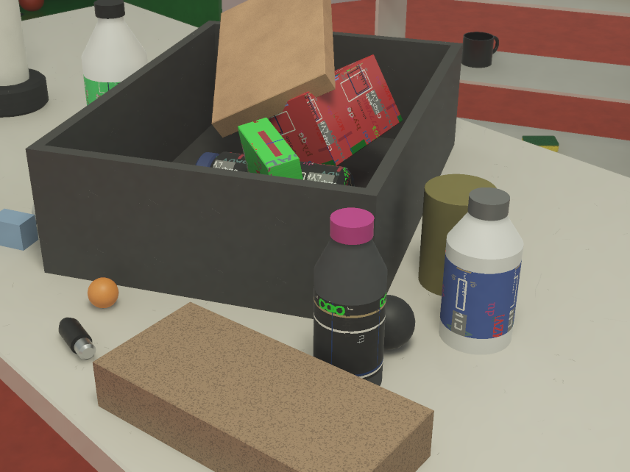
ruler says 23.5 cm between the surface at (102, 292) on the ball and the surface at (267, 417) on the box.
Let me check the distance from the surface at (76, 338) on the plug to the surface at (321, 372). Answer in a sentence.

From the surface at (76, 338) on the plug to the surface at (321, 372) it is 20.4 cm.

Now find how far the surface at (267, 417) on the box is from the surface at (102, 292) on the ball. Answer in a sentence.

The segment joining the surface at (102, 292) on the ball and the surface at (267, 417) on the box has a length of 23.5 cm.

